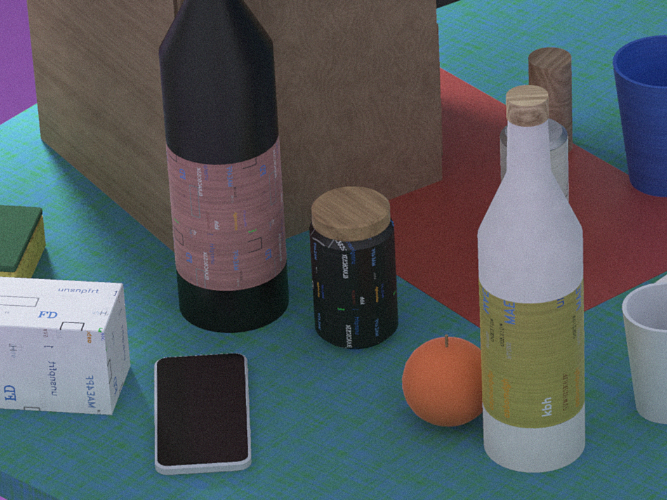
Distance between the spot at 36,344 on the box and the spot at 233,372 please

16 centimetres

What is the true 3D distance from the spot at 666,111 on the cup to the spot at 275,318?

37 centimetres

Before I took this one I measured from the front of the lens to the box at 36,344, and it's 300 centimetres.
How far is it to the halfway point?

150 centimetres

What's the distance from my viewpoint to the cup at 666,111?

321 centimetres

